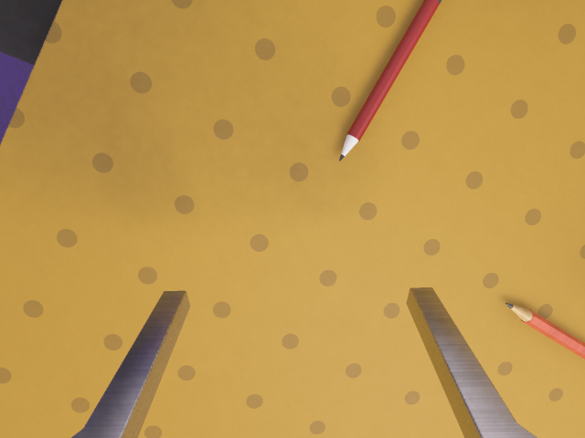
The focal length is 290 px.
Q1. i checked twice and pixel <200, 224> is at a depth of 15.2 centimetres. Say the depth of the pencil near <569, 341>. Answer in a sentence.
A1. Seen from the camera, the pencil near <569, 341> lies at a depth of 17.3 centimetres.

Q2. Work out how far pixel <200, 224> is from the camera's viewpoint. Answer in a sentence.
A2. Seen from the camera, pixel <200, 224> lies at a depth of 15.2 centimetres.

